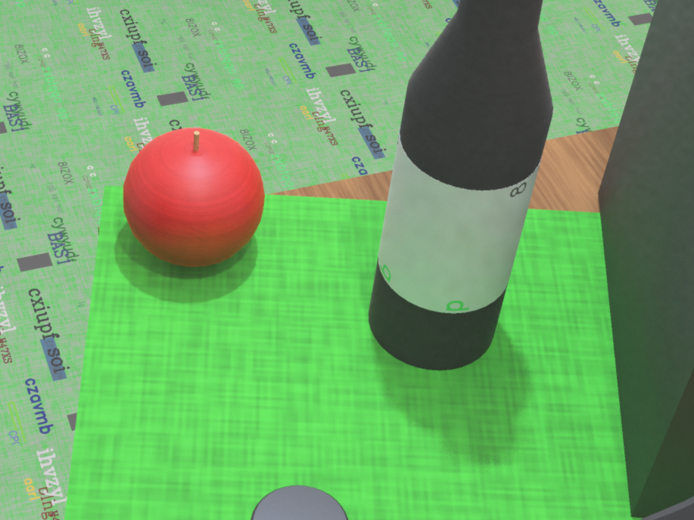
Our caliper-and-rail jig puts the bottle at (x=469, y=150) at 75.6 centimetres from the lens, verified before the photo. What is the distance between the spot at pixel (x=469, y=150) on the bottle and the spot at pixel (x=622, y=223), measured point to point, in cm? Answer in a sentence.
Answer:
Between the spot at pixel (x=469, y=150) on the bottle and the spot at pixel (x=622, y=223), the distance is 19.6 centimetres.
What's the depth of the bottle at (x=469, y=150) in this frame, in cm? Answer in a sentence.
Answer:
The camera depth at the bottle at (x=469, y=150) is 75.6 centimetres.
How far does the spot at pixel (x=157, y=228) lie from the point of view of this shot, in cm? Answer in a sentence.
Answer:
In camera coordinates, the spot at pixel (x=157, y=228) has a depth of 87.1 centimetres.
